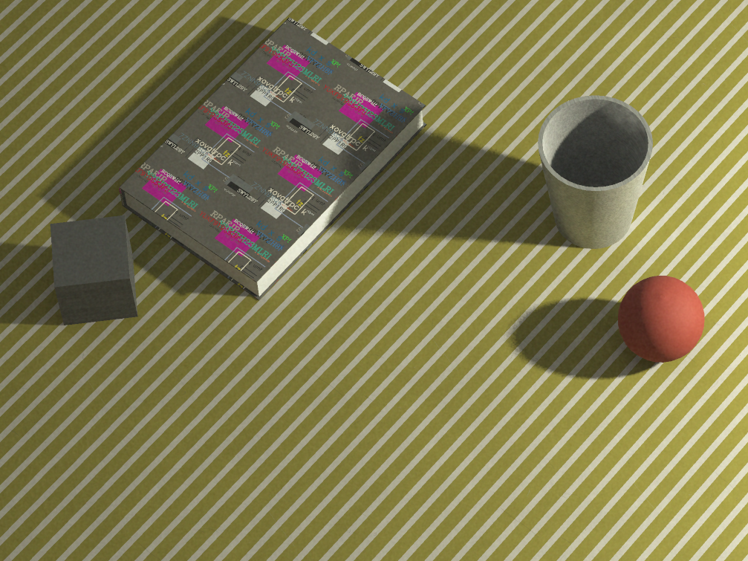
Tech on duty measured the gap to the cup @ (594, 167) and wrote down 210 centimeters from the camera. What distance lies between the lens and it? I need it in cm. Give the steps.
Distance = 210.0 cm (from the question)
Answer: 210.0 cm
